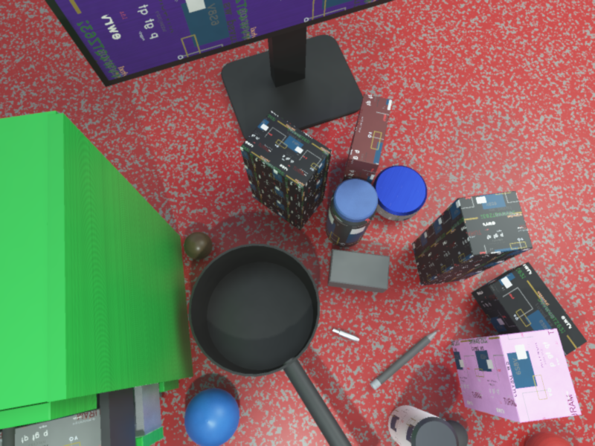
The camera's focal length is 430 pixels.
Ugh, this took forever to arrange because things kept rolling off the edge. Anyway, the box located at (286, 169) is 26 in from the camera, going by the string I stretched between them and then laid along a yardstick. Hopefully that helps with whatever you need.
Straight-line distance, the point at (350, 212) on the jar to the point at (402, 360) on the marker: 11.7 in.
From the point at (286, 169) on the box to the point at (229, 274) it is 10.8 in.
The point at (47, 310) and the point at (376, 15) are 37.5 in apart.
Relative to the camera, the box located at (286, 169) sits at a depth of 26 in.
